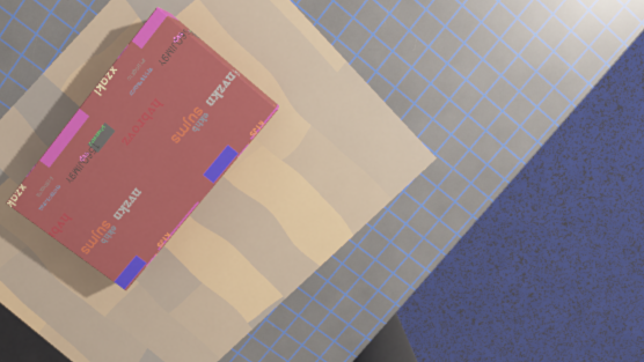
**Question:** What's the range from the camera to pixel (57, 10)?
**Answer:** around 39.4cm

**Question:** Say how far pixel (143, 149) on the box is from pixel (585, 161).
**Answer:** around 113.8cm

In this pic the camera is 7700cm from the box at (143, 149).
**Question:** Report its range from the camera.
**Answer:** That 7700cm doesn't fit this picture. I'd estimate 37.6cm.

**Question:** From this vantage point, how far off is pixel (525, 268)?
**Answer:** around 129.2cm

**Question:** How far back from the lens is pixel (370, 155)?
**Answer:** around 42.9cm

